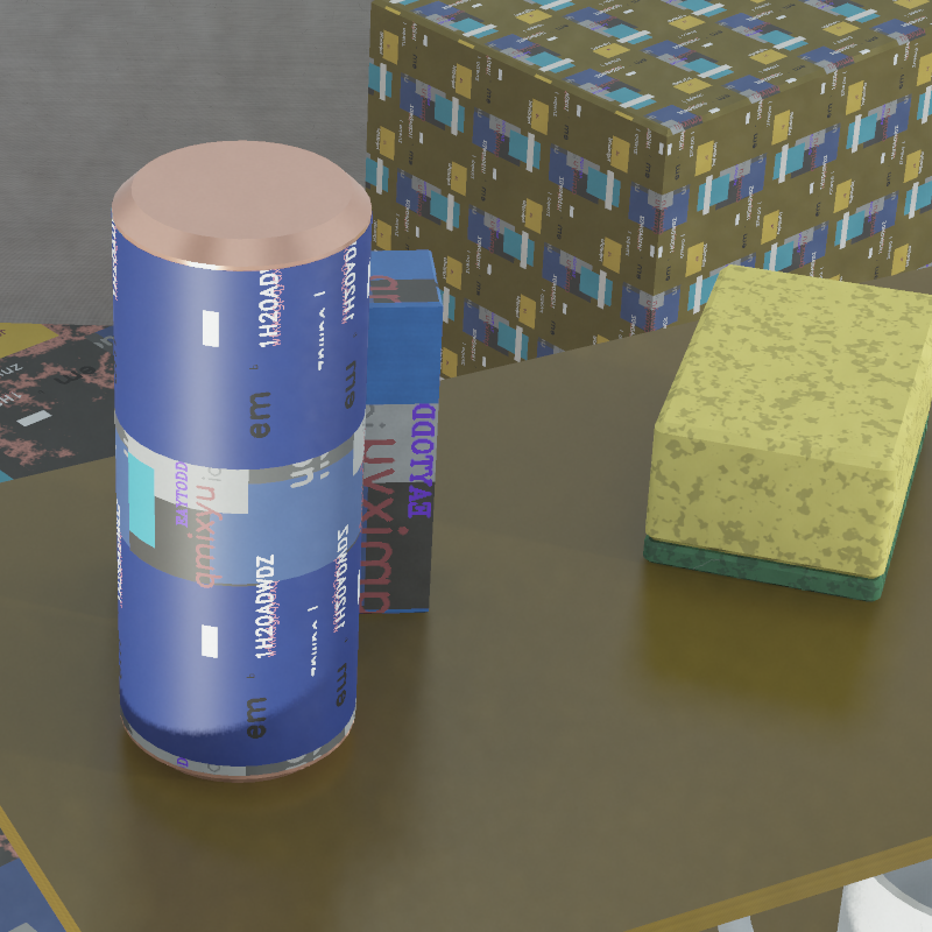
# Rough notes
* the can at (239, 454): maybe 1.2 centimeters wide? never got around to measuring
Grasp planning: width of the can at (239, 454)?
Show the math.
Depth ~ 64.2 cm
Edges: (115, 461), (364, 461)
Apparent span = 364 - 115 = 249 px
Focal length ~ 3060 px
Physical span = depth * apparent span / focal length = 64.2 * 249 / 3060 = 5.2 cm
